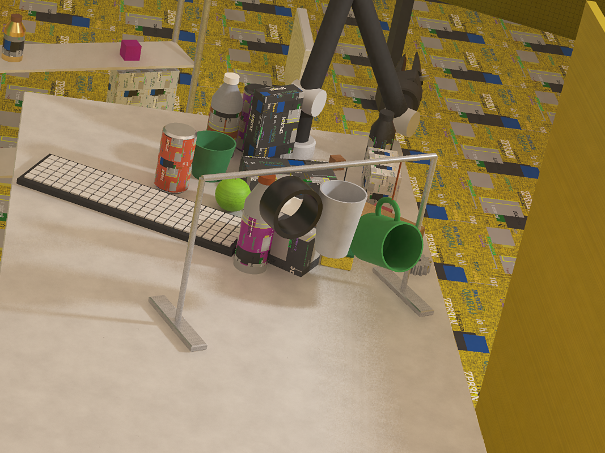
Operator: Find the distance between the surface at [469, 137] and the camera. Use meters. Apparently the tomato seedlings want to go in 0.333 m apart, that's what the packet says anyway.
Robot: 5.67 m.
